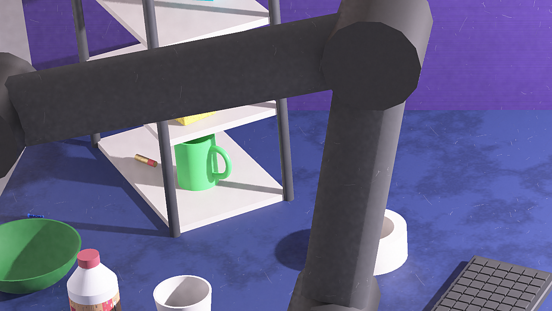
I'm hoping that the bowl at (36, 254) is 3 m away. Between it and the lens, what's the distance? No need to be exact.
Around 2.5 m.

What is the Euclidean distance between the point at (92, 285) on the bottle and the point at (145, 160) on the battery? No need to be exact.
Around 0.5 m.

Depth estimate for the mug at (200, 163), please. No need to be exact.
Around 2.6 m.

